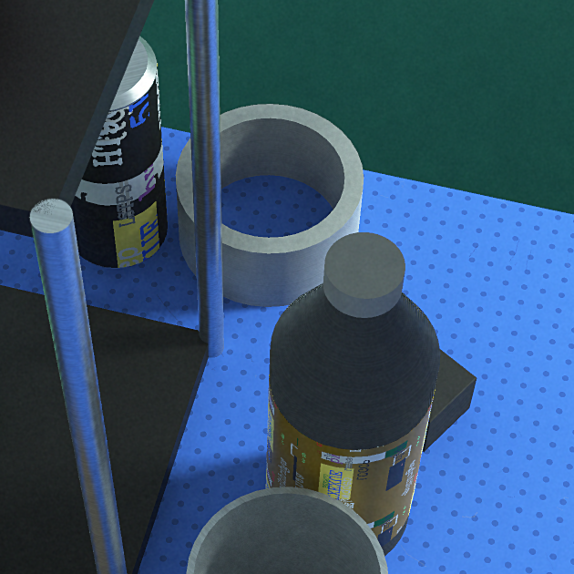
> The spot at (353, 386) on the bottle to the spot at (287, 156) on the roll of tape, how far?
26.2 centimetres
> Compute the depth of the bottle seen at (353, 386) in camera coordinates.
61.6 centimetres.
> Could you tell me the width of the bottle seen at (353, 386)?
Probably around 6.6 centimetres.
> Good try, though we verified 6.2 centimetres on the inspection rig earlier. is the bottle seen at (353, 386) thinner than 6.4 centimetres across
Yes
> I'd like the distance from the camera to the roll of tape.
It's 80 centimetres away.
